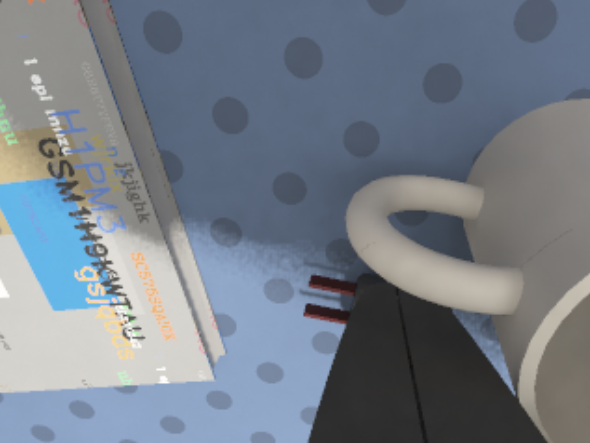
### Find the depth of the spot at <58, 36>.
0.143 m

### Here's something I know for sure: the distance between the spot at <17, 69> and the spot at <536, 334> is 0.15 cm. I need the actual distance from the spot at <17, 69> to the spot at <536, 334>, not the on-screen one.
About 0.151 m, going by the photo. Is 0.15 cm a typo?

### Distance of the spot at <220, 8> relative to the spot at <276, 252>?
0.08 m

